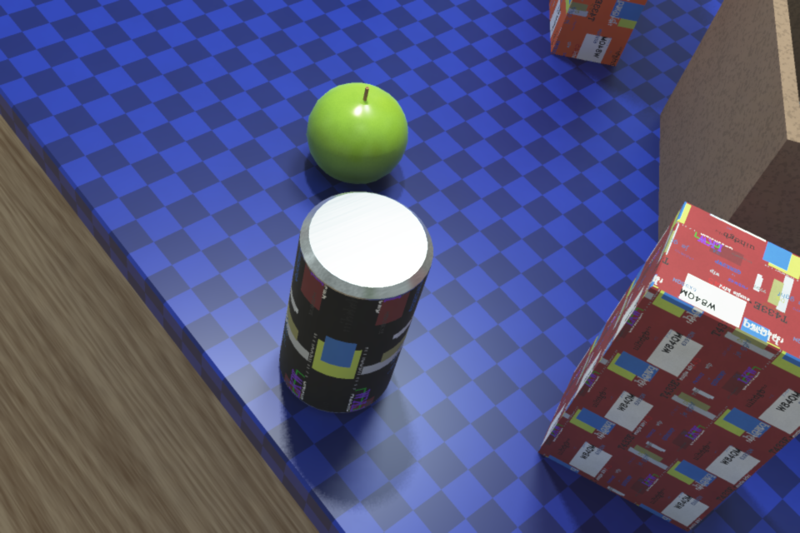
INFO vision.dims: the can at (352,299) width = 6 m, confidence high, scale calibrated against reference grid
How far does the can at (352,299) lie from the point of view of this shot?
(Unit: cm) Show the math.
6 m can't be right, so I'll go by the picture.
Real size ≈ 6.3 cm
Opposite edges: (290, 292), (414, 313)
Size in pixels = √((414 − 290)² + (313 − 292)²) = 126 px
Focal length ≈ 960 px
Distance = focal length × real size ÷ size in pixels = 960 × 6.3 ÷ 126 = 48.0 cm
